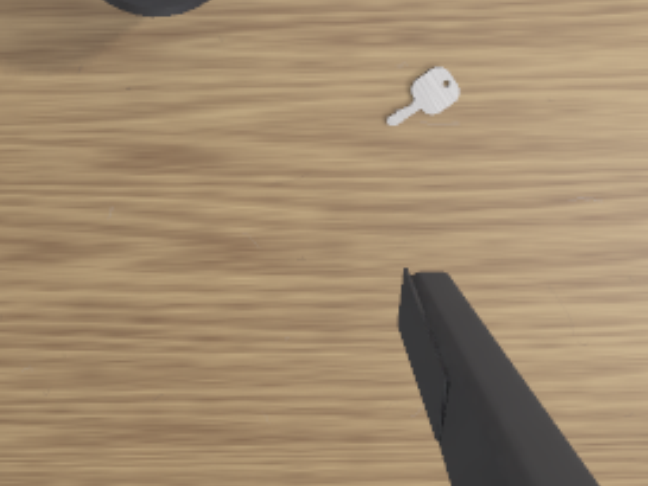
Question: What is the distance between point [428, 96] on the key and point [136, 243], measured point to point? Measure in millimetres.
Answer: 174 millimetres

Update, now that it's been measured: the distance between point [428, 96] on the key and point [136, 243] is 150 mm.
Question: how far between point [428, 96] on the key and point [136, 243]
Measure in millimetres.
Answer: 150 millimetres

